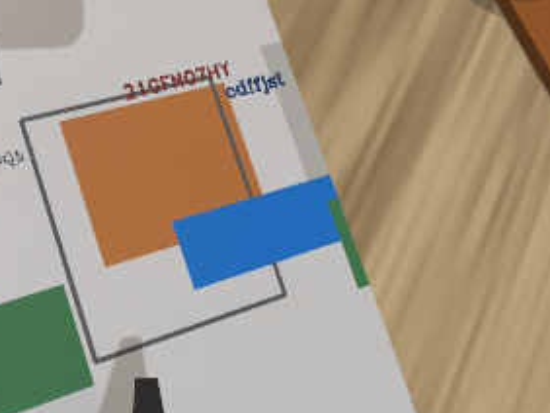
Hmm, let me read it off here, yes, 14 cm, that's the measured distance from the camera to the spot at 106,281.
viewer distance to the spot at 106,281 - 14 cm
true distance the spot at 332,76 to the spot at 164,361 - 6 cm
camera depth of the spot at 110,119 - 15 cm
